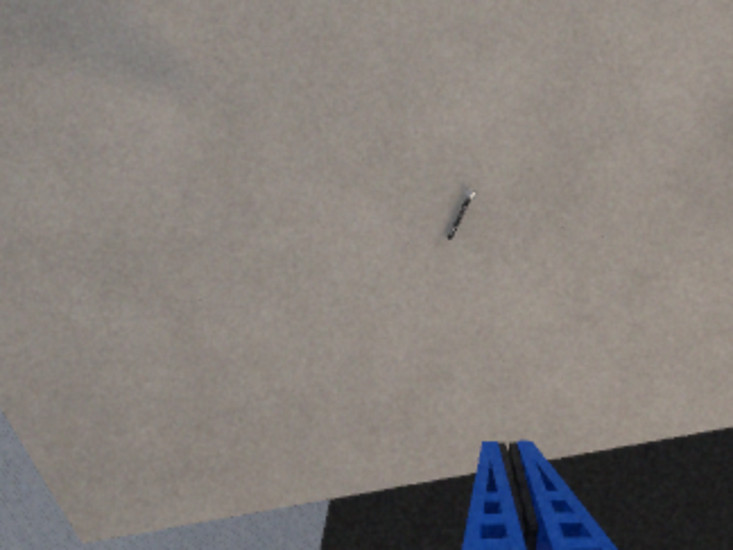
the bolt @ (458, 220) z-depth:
25.4 centimetres
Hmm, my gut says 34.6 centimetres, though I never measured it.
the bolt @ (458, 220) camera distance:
25.4 centimetres
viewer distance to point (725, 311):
26.1 centimetres
